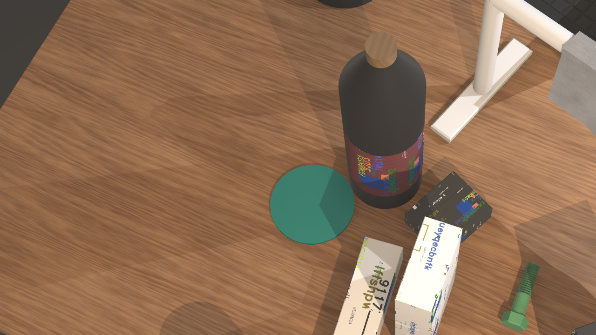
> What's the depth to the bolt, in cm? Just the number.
117.2
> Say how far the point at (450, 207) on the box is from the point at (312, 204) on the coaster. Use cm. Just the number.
16.5
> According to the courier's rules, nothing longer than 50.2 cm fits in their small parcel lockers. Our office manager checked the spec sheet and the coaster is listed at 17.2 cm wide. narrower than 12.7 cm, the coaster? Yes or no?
No
